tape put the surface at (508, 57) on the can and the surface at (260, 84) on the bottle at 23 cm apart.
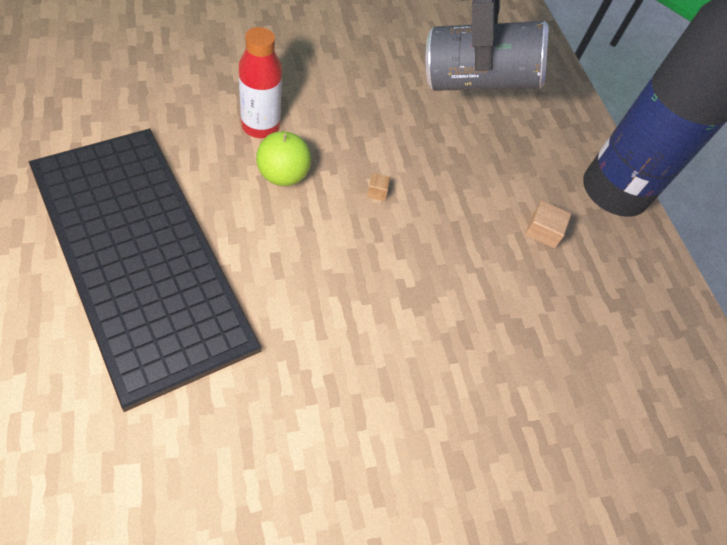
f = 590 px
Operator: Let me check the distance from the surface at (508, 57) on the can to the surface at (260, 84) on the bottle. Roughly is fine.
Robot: 23 cm
